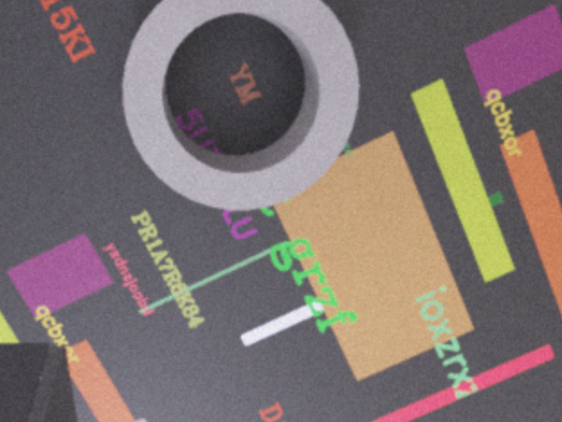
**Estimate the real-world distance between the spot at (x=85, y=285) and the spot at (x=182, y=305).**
5.8 centimetres

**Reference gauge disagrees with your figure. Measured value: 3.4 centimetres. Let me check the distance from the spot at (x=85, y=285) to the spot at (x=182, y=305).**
3.4 centimetres

